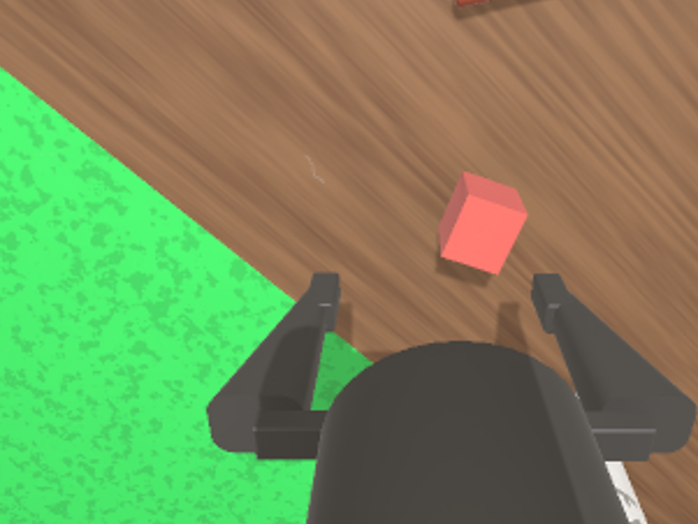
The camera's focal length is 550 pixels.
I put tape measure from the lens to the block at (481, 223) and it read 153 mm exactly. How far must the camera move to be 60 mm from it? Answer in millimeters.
That would be 93 mm.
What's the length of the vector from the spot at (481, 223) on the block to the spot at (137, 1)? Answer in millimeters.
113 mm
